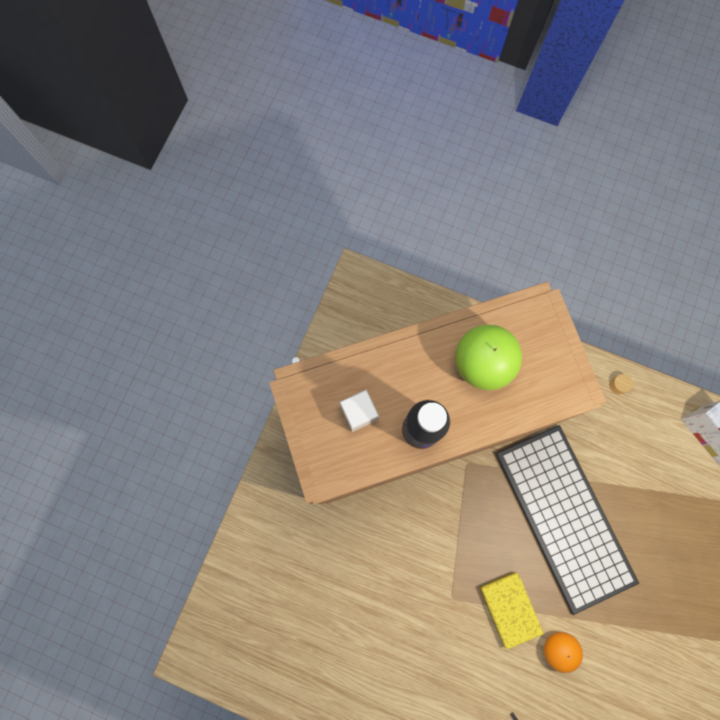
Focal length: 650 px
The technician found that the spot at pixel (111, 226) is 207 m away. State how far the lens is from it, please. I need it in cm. That 207 m doesn't fit this picture. I'd estimate 207 centimeters.
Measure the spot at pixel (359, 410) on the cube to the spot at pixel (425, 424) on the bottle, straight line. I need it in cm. ~11 centimeters
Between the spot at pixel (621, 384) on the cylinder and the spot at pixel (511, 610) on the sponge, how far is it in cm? ~45 centimeters
